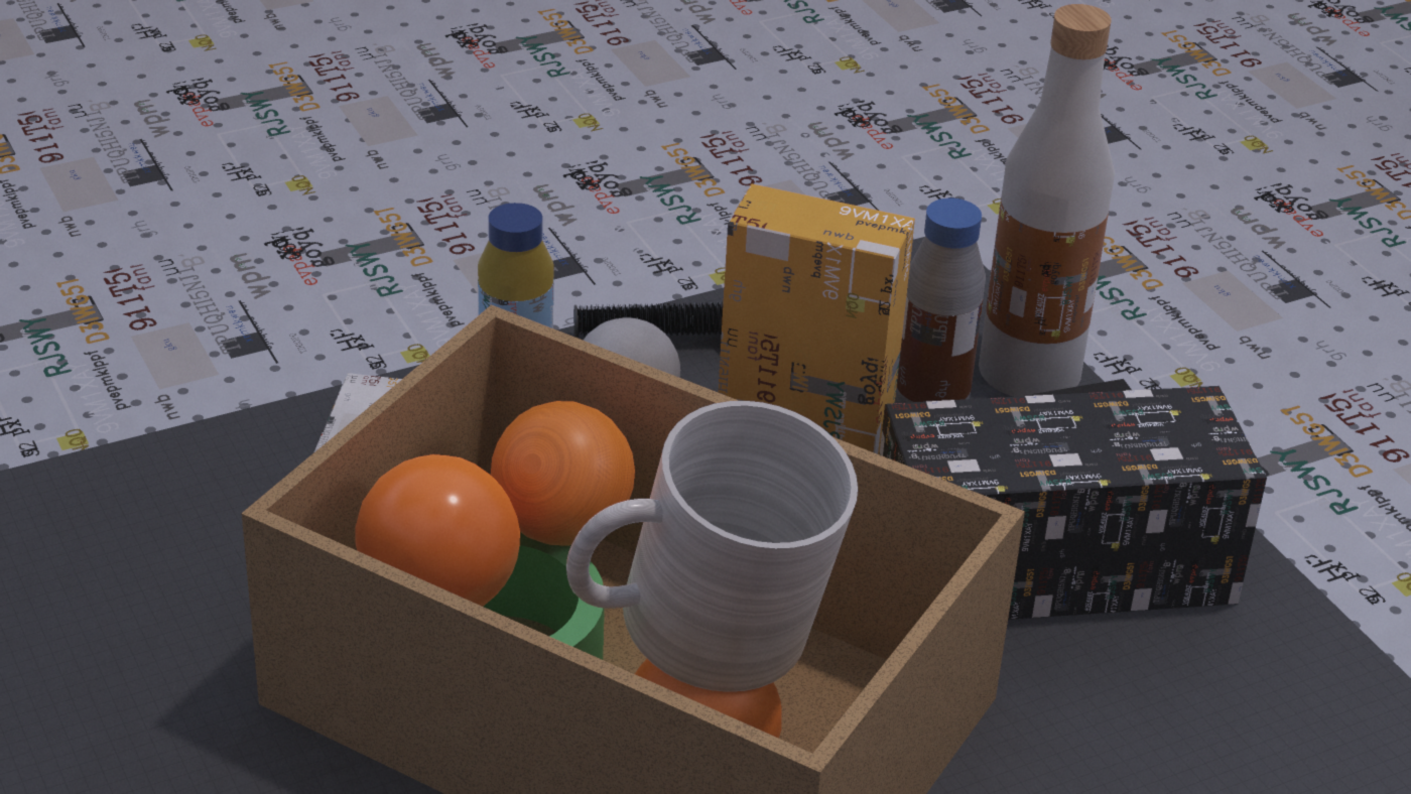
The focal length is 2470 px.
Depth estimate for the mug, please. Along the camera's viewing axis, the mug is 1.06 meters out.
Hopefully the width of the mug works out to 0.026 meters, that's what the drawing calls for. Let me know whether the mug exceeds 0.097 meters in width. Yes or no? yes
